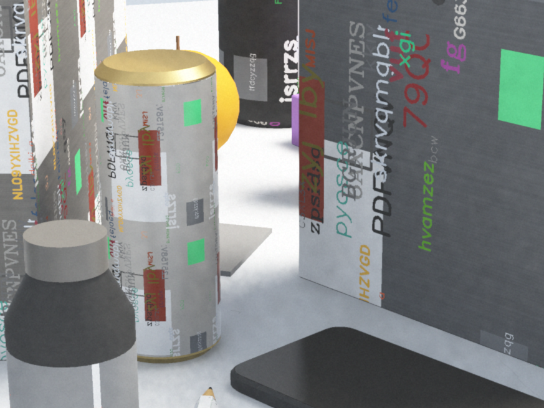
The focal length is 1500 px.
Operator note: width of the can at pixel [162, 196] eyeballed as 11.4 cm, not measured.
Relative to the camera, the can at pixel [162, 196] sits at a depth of 64.6 cm.
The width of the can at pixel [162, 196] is 5.2 cm.
